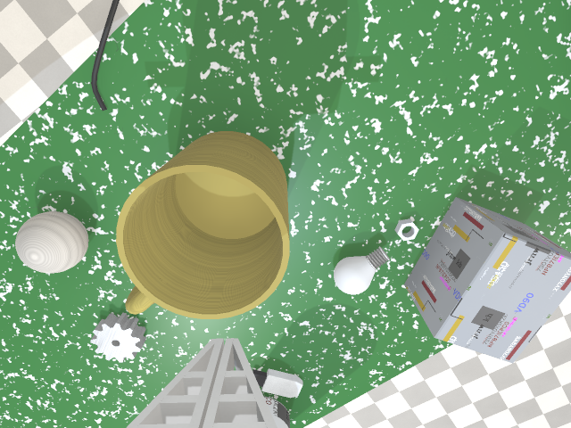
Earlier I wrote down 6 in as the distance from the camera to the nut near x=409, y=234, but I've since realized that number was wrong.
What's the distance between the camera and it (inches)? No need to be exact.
10 in

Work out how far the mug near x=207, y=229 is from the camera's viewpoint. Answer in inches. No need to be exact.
10 in

